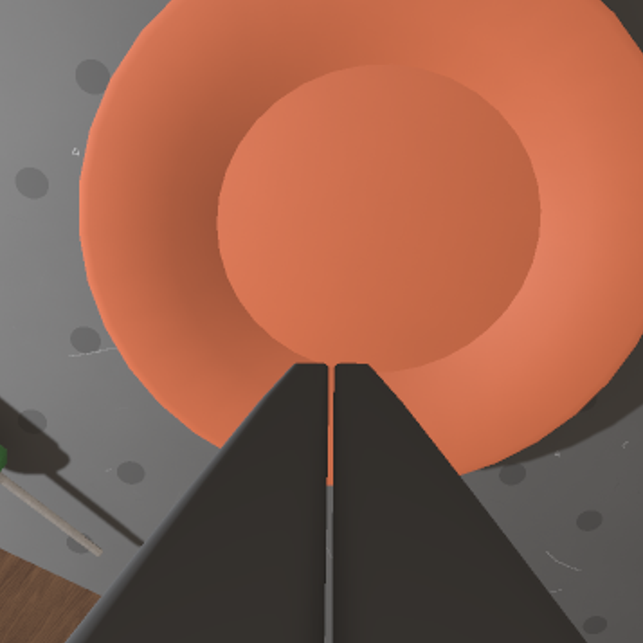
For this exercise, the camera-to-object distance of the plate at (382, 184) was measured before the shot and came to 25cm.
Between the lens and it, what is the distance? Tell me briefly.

The camera is separated from the plate at (382, 184) by 25cm.

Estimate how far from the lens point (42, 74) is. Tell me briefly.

The camera is separated from point (42, 74) by 23.8cm.

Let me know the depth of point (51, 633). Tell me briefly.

The scene depth at point (51, 633) is 153.9cm.

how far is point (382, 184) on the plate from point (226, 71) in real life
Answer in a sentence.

Going straight from point (382, 184) on the plate to point (226, 71) covers 6.2cm.

